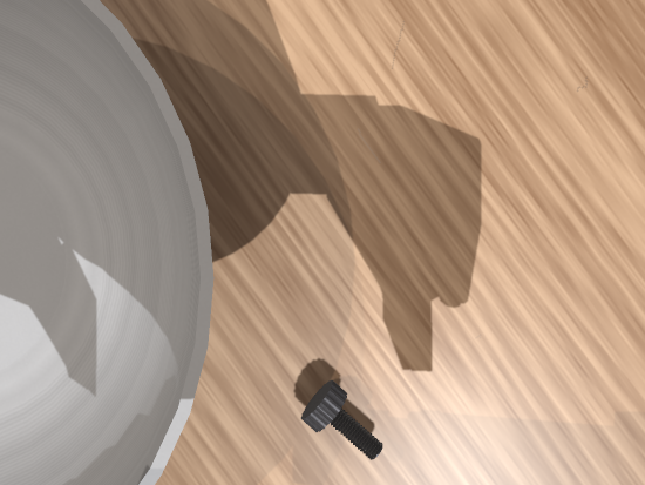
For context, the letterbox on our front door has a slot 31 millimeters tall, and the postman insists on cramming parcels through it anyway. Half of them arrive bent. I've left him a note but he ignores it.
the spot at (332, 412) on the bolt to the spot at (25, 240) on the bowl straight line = 105 millimeters
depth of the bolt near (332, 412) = 164 millimeters
